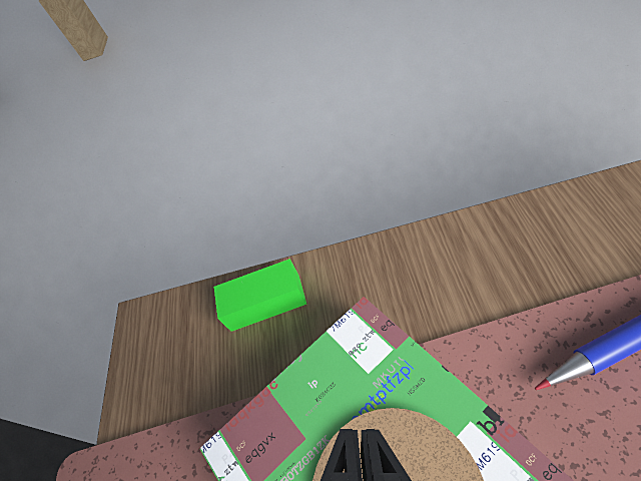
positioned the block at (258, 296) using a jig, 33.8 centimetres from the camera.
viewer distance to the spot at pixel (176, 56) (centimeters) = 224.2
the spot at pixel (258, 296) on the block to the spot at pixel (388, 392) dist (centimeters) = 13
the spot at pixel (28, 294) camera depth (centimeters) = 147.3
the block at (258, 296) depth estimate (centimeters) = 33.8
